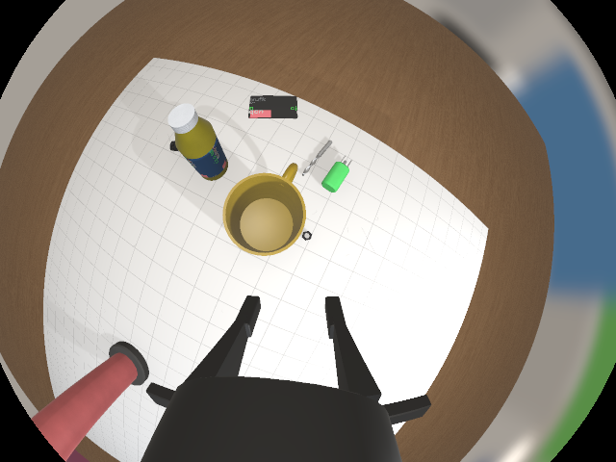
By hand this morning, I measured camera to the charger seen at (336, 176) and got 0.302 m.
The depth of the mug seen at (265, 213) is 0.301 m.
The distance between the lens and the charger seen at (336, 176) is 0.302 m.
